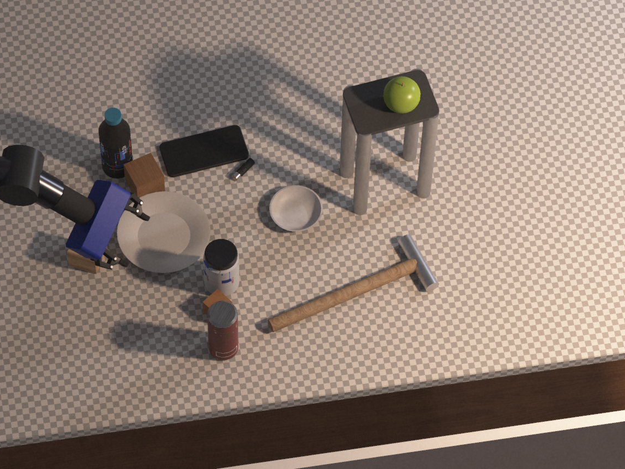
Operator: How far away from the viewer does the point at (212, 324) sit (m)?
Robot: Approximately 4.66 m
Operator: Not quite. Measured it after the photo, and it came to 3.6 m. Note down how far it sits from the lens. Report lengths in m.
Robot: 3.6 m
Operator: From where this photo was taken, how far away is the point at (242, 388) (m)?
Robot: Approximately 3.67 m
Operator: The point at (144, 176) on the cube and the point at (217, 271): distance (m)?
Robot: Approximately 0.2 m
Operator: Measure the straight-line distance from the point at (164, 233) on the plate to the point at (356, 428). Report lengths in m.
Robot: Approximately 0.72 m
